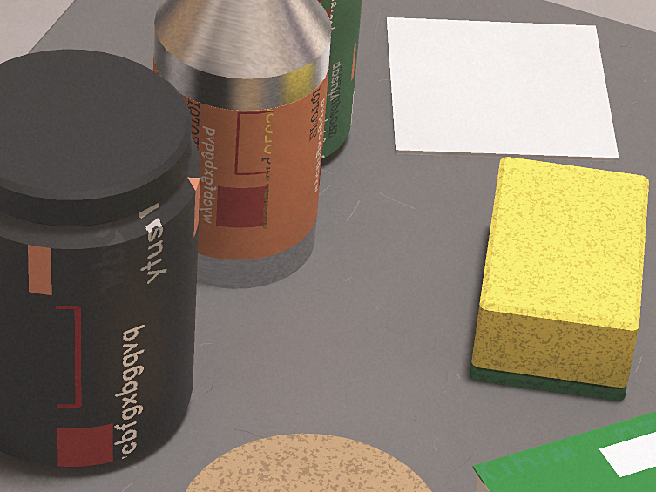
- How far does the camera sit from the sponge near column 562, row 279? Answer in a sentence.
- It's 92.2cm away.
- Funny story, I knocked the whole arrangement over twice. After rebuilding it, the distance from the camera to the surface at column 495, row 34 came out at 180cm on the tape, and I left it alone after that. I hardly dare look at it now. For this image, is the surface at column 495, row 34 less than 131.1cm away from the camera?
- No
